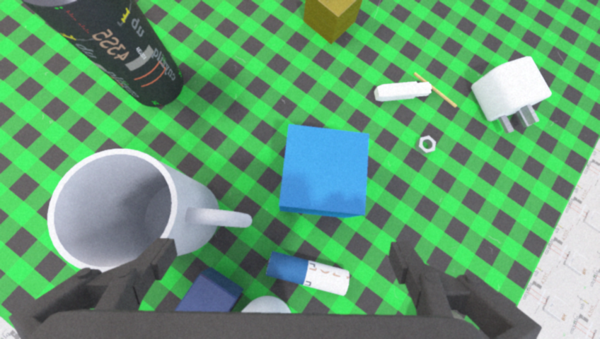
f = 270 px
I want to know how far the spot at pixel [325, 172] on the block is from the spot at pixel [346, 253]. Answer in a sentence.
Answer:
The distance is about 9.5 cm.
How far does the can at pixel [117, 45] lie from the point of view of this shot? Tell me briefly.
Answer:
18.5 cm or so.
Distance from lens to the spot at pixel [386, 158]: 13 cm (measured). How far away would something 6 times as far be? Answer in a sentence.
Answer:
That comes to 78 cm.
